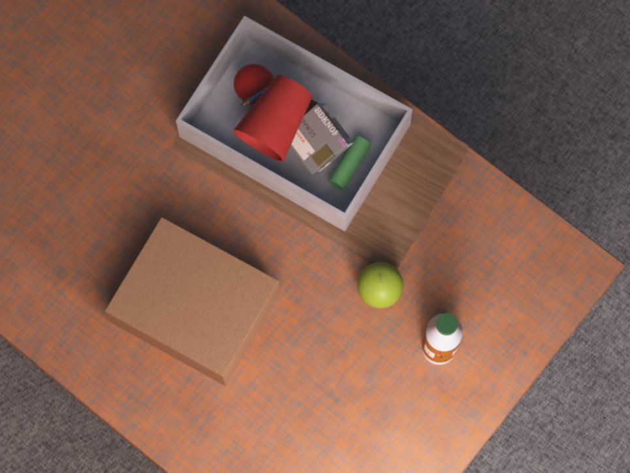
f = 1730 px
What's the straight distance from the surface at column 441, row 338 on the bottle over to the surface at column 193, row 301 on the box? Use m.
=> Straight line: 0.37 m.
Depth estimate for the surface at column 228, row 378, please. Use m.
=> Roughly 2.57 m from the viewpoint.
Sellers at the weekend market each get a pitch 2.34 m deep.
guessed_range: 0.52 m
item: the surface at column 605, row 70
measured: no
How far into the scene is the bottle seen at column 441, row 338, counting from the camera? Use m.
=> The bottle seen at column 441, row 338 sits about 2.47 m away.
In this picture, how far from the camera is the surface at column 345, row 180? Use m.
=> 2.65 m or so.
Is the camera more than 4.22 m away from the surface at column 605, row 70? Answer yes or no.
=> no
